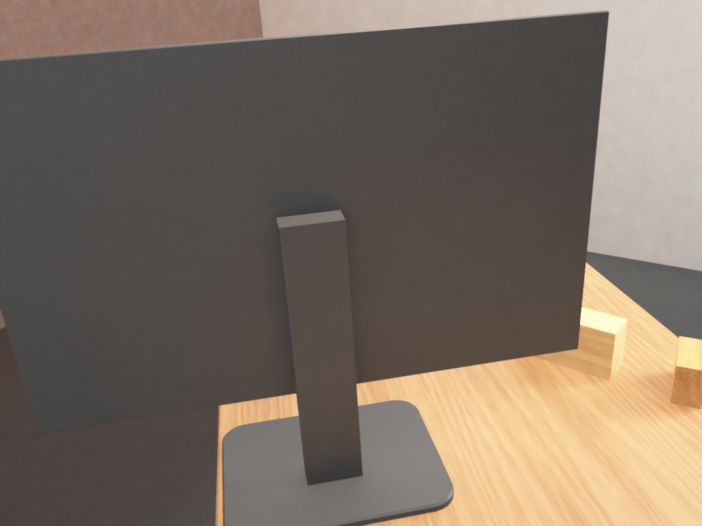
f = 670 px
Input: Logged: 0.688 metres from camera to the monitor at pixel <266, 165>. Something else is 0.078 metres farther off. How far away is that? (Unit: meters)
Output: 0.766 metres.
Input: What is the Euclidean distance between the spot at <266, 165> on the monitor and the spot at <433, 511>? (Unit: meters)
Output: 0.445 metres.
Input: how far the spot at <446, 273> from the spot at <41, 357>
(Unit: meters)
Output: 0.462 metres.
